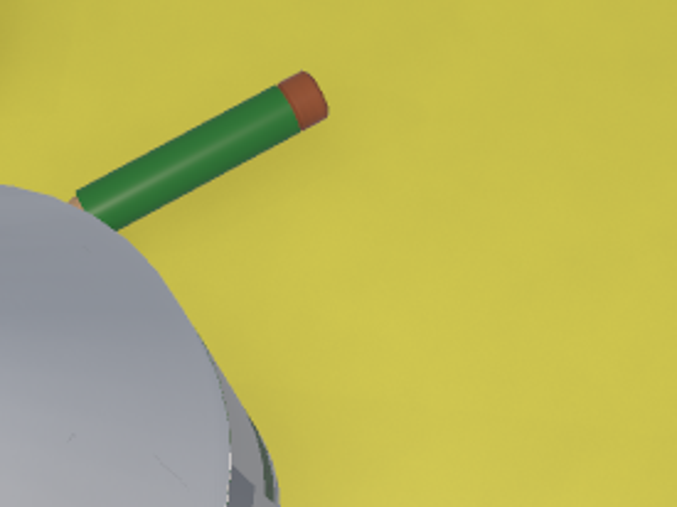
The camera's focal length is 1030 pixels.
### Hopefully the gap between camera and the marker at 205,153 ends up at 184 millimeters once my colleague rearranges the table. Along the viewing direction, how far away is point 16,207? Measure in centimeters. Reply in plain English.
It's 11.4 centimeters away.

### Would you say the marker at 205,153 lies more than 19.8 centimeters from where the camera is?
Yes

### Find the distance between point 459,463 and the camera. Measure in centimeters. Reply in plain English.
The camera is 25 centimeters from point 459,463.

